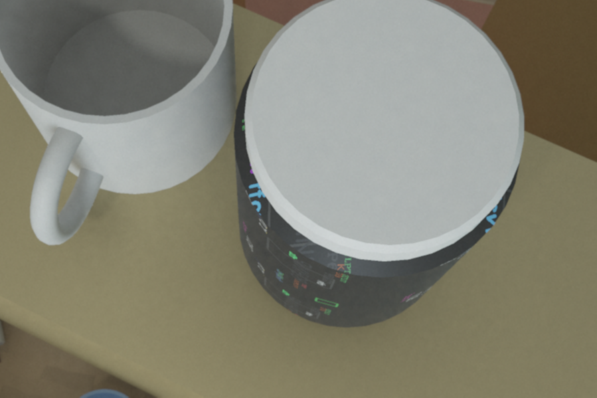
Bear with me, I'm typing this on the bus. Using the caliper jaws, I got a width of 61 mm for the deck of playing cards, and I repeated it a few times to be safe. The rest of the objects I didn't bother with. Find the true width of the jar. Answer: around 86 mm
